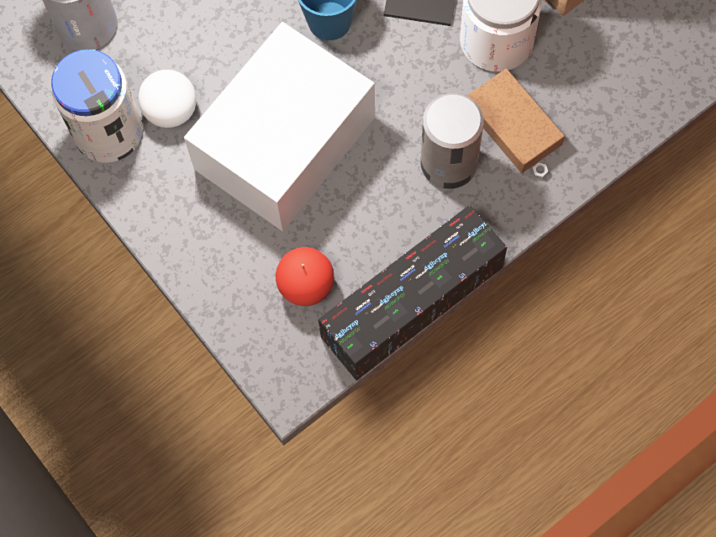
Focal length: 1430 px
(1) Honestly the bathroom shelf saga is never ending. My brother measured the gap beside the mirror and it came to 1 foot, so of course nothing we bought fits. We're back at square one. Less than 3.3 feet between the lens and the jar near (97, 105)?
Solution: No
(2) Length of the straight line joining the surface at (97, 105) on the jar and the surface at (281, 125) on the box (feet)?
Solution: 0.7
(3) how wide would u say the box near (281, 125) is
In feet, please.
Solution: 0.6
